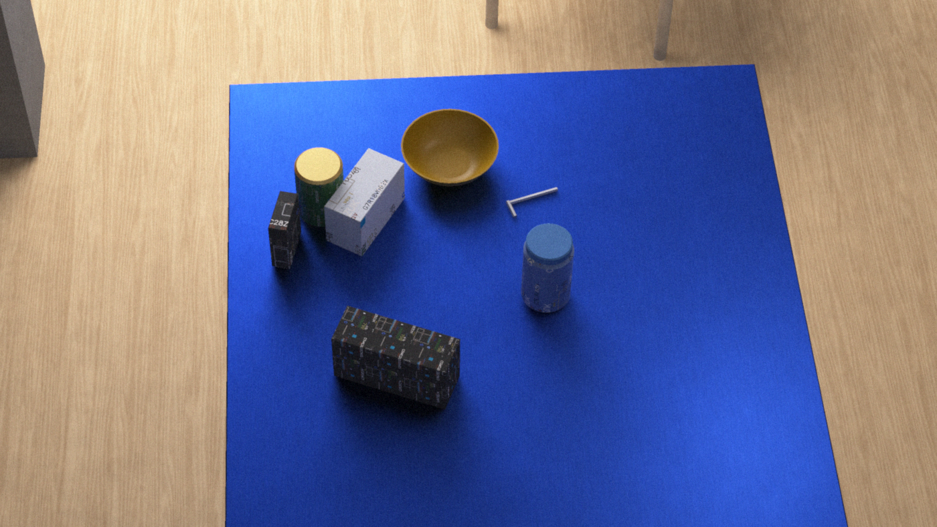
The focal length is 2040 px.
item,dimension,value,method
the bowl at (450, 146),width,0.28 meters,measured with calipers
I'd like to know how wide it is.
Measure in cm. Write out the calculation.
True size ≈ 28.0 cm (from the question)
Answer: 28.0 cm
